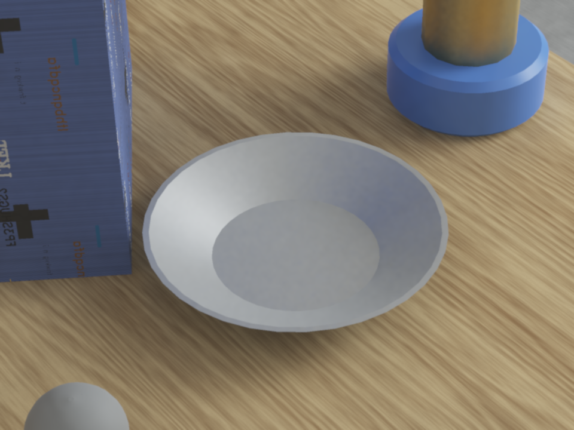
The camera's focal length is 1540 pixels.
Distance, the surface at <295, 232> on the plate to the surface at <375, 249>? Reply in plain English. About 41 millimetres, straight-line.
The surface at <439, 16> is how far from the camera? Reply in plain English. Depth: 786 millimetres.
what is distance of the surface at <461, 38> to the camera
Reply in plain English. Its depth is about 787 millimetres.
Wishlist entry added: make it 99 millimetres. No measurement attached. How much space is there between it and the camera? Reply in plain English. Roughly 787 millimetres.
